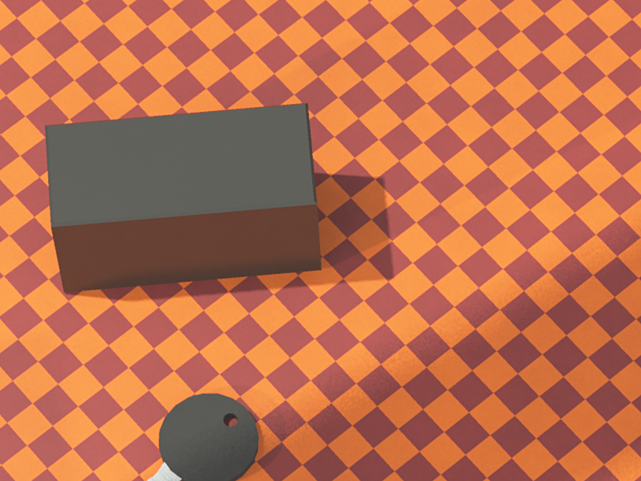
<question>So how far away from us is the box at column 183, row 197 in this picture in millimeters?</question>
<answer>1093 millimetres.</answer>
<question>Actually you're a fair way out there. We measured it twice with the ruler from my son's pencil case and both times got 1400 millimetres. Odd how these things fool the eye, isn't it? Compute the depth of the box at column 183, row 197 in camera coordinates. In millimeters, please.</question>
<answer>1400 millimetres.</answer>
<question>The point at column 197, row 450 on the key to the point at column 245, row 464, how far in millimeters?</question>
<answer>17 millimetres.</answer>
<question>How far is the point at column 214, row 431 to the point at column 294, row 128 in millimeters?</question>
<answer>109 millimetres.</answer>
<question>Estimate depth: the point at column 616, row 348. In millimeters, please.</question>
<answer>1431 millimetres.</answer>
